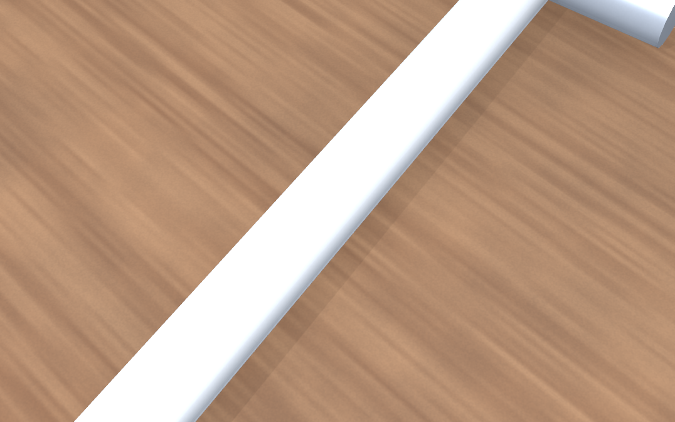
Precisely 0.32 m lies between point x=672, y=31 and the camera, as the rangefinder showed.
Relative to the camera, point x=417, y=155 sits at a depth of 0.28 m.
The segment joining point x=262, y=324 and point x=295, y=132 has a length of 0.077 m.
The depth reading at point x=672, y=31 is 0.32 m.
